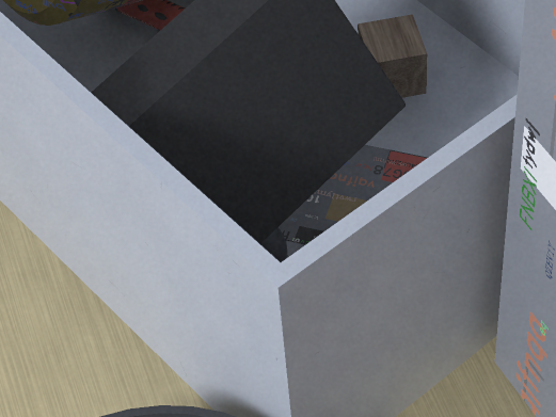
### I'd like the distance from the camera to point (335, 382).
524 mm

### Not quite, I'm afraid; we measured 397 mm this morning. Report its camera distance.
397 mm

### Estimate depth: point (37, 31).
530 mm

